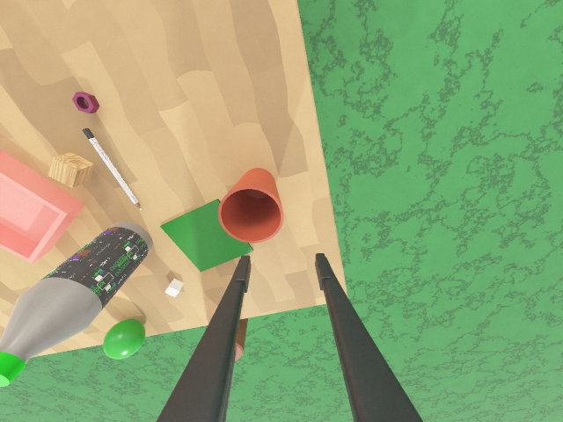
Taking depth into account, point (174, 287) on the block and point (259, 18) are 40 cm apart.
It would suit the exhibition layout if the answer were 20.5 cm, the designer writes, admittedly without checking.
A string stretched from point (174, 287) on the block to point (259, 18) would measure 40 cm.
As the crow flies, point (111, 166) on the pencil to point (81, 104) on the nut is 7.4 cm.
